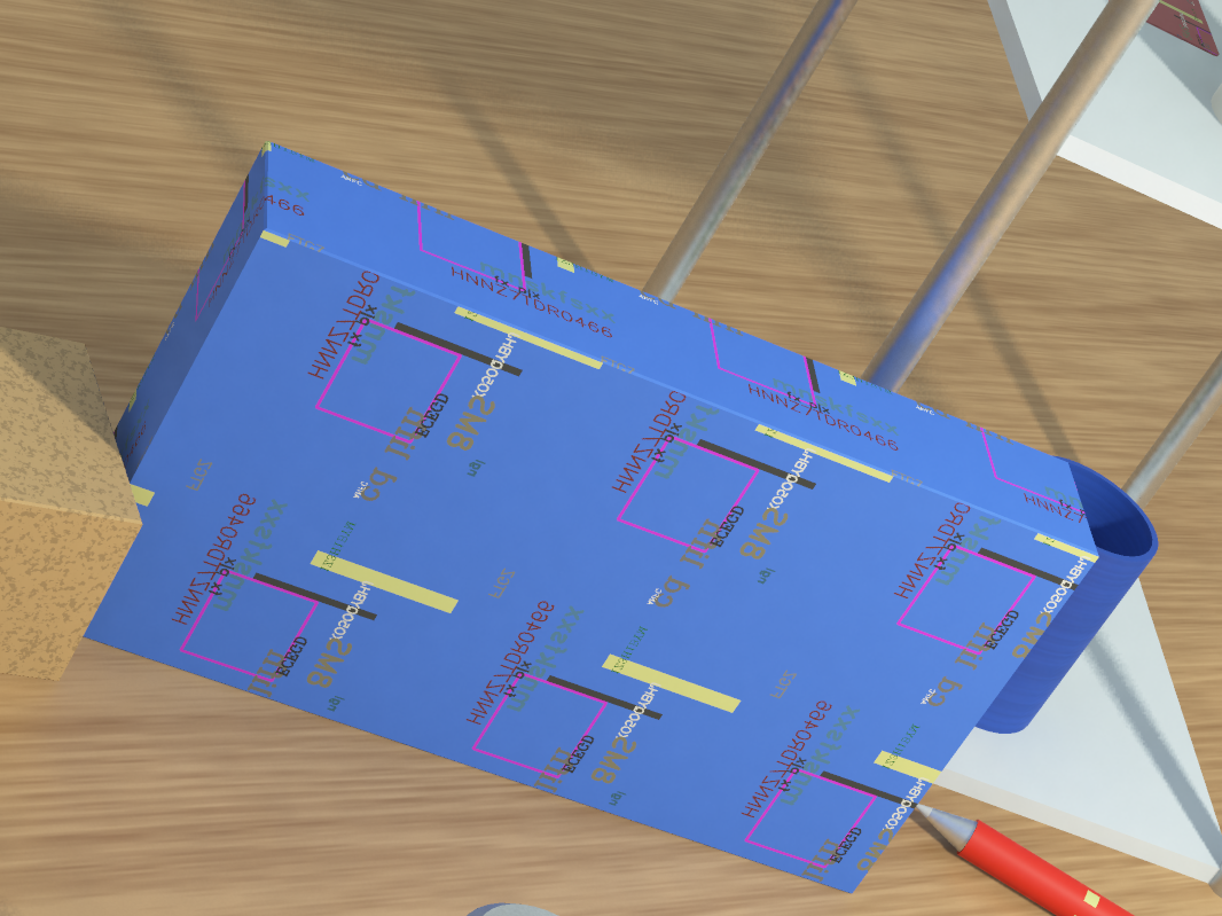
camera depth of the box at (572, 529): 114 cm
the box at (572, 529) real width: 19.2 cm
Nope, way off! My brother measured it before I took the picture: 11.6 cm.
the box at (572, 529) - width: 11.6 cm
